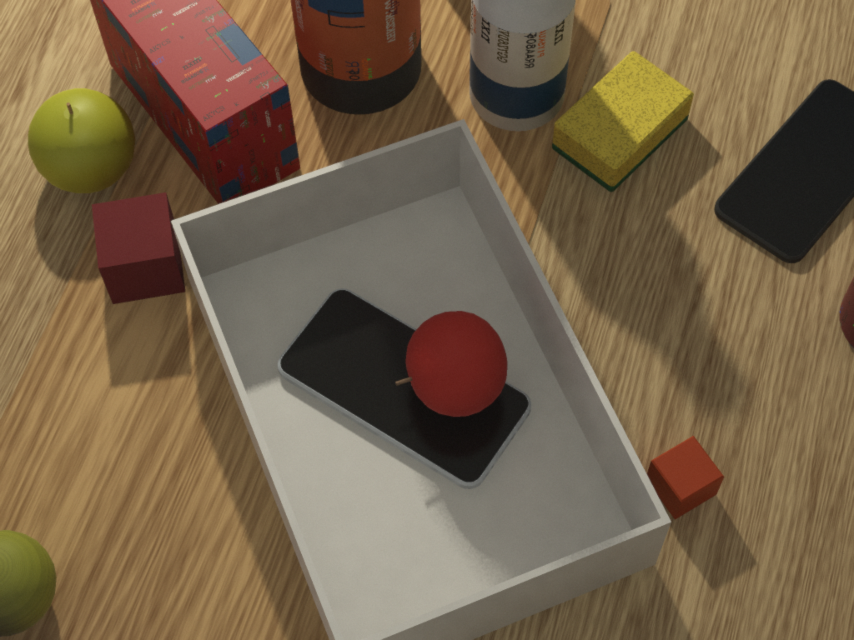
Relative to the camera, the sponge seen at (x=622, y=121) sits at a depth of 1054 mm.
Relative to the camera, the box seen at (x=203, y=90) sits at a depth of 987 mm.
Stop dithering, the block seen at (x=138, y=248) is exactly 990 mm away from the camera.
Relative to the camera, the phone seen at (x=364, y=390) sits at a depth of 983 mm.
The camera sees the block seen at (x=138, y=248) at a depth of 990 mm.
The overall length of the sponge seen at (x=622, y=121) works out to 90 mm.
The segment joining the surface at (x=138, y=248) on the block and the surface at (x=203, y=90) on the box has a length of 110 mm.
